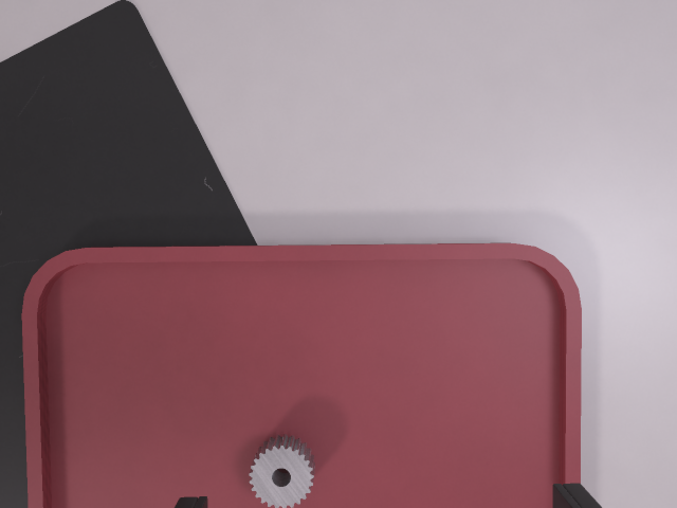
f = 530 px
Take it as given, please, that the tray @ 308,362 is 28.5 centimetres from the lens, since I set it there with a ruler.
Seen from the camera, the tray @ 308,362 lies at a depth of 28.5 centimetres.
